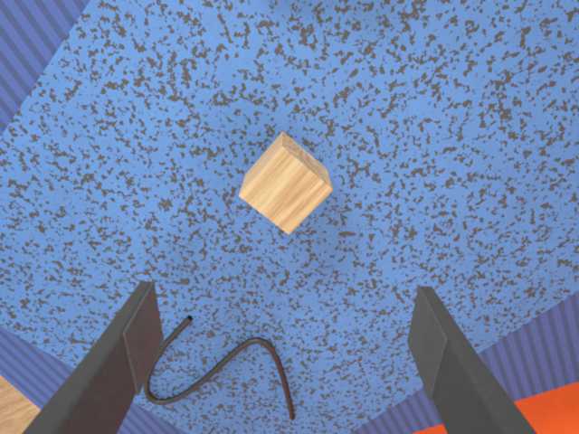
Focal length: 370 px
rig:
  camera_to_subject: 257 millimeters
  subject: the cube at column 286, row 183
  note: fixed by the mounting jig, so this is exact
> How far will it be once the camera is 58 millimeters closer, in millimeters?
199 millimeters
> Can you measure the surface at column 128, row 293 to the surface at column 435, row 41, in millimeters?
339 millimeters
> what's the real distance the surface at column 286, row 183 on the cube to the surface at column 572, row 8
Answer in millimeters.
231 millimeters
